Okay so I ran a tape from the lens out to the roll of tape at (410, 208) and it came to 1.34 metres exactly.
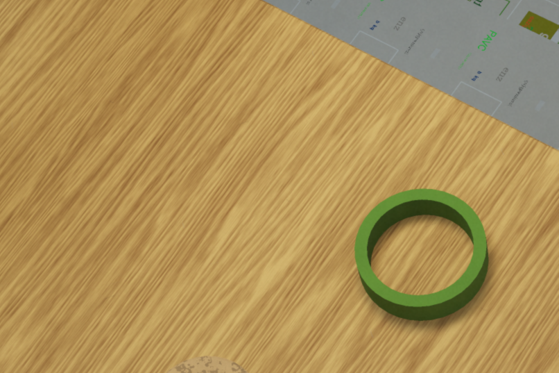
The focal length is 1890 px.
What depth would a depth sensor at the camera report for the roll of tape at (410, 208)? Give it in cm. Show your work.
Distance = 134.0 cm (as stated)
There's nothing to calculate: the depth is 134.0 cm.
